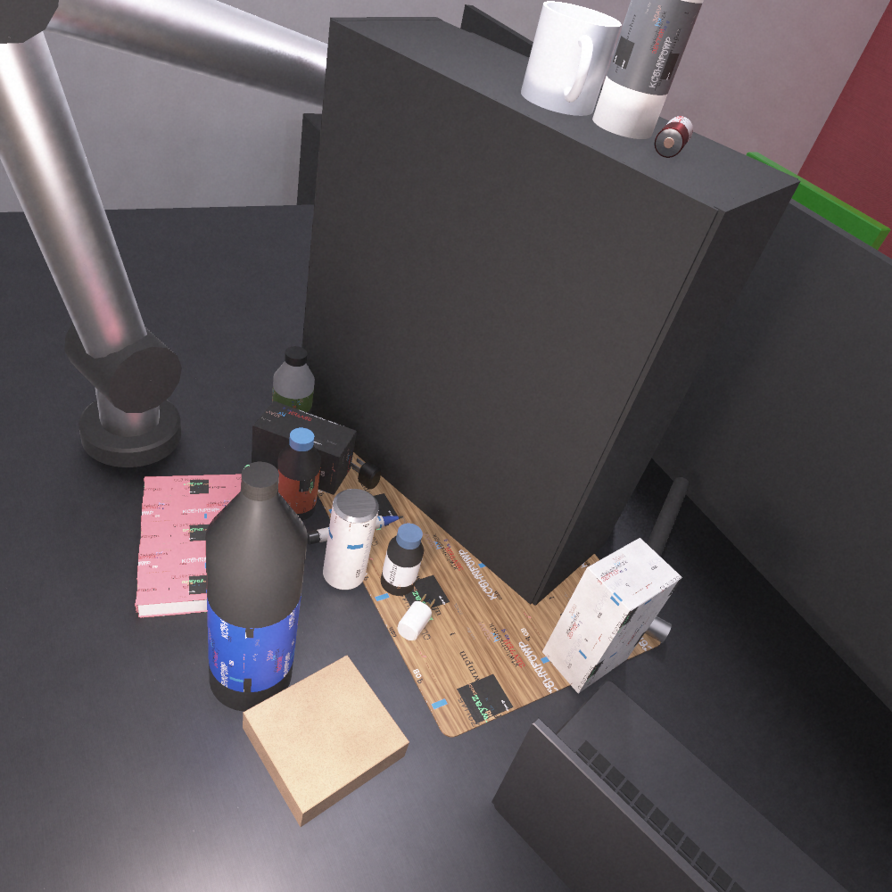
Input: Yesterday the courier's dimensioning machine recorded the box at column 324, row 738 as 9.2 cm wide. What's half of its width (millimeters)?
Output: Going by the figure you gave, it's 46 mm.
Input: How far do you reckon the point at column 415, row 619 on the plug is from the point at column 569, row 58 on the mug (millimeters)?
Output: 440 mm
